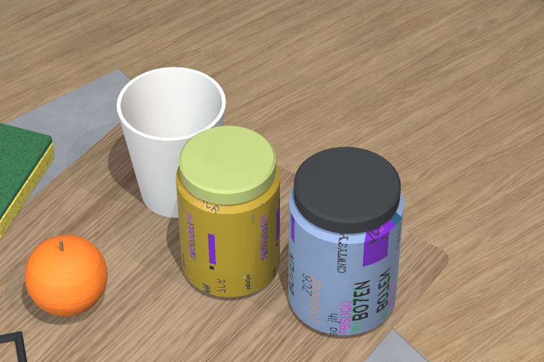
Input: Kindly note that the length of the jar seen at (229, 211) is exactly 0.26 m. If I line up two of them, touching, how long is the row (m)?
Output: 0.52 m
